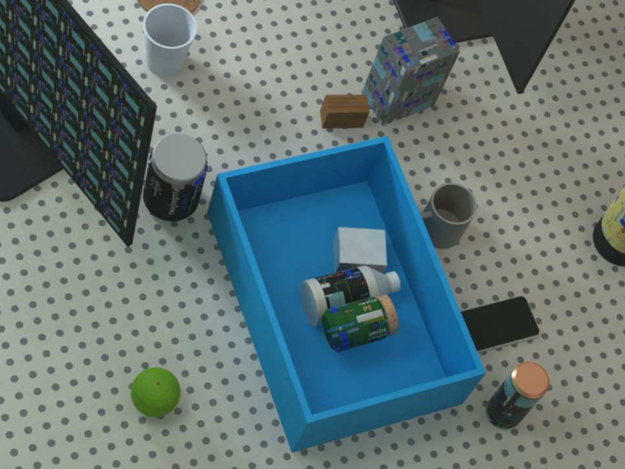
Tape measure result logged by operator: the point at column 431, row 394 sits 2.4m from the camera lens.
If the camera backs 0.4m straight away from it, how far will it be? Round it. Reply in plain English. That comes to 2.8m.
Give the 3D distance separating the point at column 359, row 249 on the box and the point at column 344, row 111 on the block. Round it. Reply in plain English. It comes to 0.3m.
